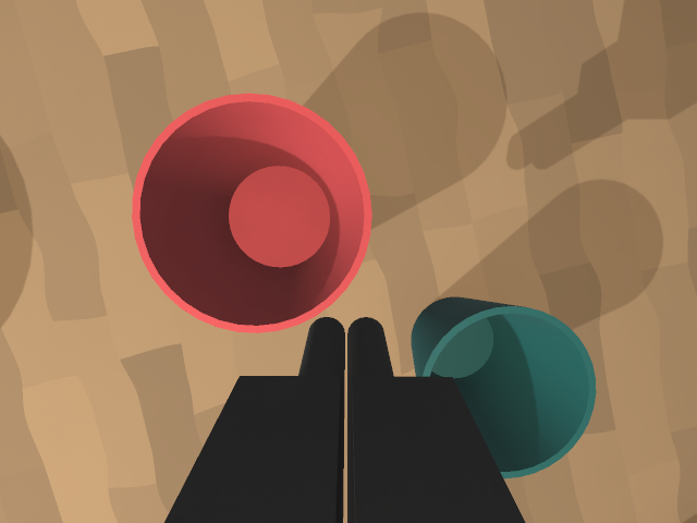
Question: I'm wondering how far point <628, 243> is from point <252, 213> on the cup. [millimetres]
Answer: Approx. 225 mm.

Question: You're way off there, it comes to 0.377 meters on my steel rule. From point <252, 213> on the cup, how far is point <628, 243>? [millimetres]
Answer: 377 mm.

